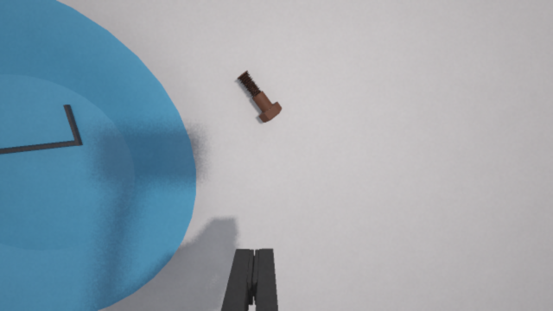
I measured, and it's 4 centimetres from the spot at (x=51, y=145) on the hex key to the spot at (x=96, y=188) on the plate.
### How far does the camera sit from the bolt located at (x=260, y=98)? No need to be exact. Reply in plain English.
It's 17 centimetres away.

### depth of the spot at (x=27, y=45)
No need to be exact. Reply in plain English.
The depth is 14 centimetres.

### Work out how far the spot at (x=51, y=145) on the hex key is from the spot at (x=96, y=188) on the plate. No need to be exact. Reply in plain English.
It comes to 4 centimetres.

